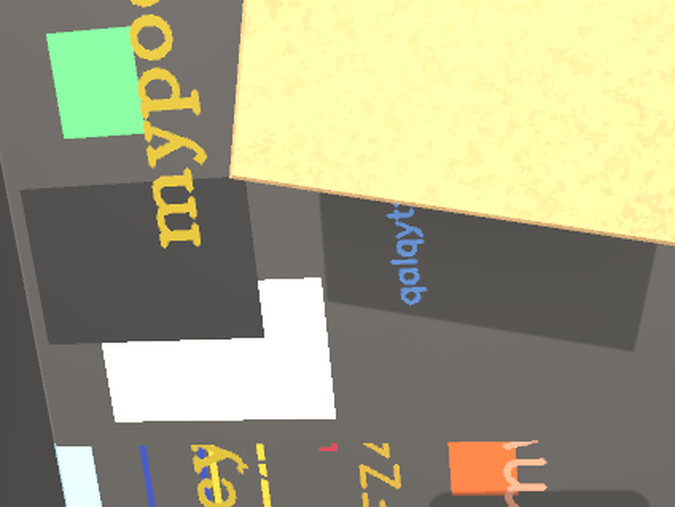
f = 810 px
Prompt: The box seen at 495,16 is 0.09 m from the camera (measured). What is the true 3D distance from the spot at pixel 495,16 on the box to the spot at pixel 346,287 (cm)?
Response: 7.6

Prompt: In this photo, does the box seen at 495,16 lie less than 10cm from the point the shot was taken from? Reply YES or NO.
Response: YES

